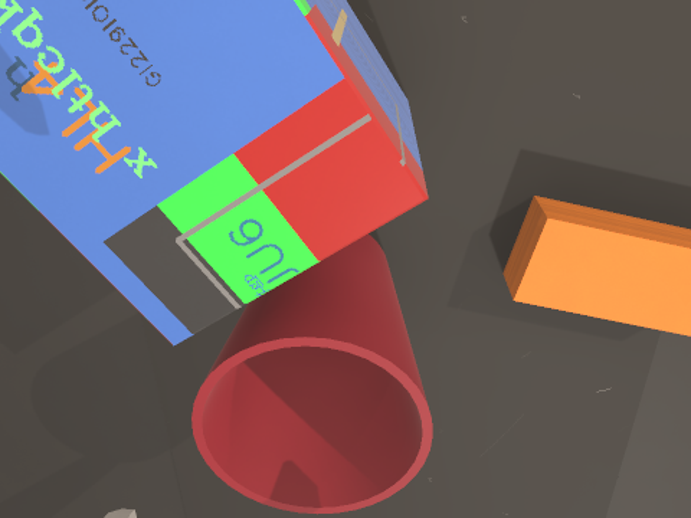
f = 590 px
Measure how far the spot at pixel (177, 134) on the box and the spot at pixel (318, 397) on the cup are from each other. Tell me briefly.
About 127mm, straight-line.

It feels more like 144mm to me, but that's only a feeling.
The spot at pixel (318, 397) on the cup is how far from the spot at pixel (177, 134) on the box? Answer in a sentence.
It comes to 127mm.

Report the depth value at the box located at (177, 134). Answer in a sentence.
It's 132mm away.

